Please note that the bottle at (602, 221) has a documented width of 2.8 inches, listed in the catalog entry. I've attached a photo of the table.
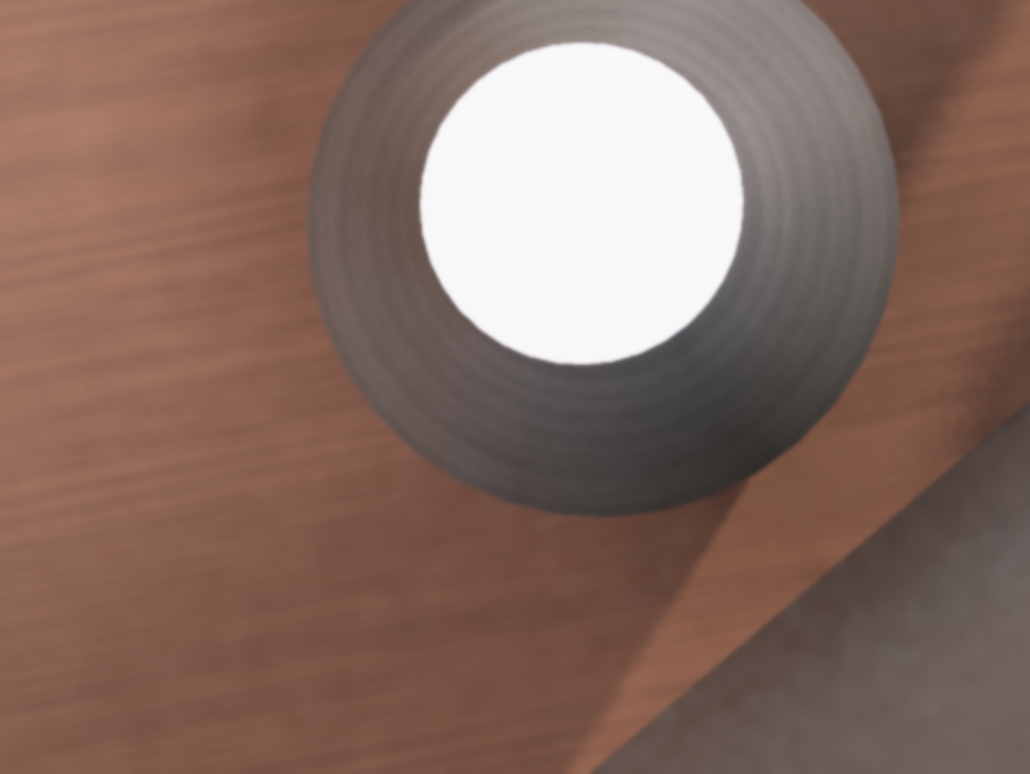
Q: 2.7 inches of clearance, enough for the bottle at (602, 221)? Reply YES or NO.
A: NO
